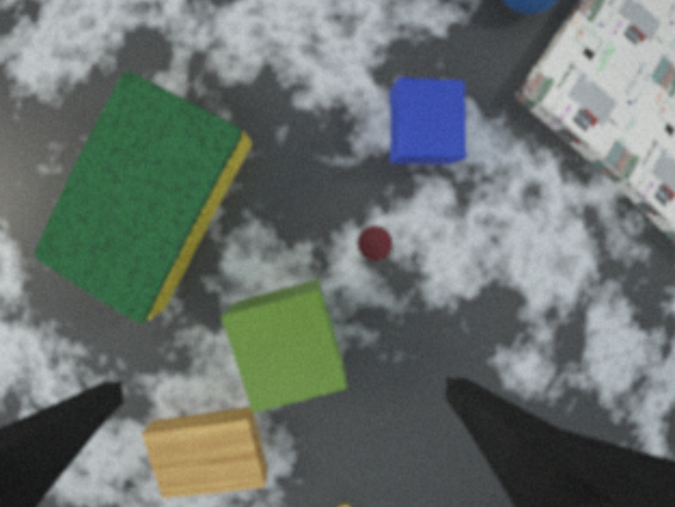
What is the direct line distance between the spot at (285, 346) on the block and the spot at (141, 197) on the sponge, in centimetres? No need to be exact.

10 cm

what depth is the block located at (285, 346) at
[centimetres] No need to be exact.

24 cm

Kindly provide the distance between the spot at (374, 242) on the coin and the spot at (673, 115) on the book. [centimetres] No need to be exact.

20 cm

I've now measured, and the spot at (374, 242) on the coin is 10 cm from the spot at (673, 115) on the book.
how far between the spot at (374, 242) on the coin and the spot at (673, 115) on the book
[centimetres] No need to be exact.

10 cm

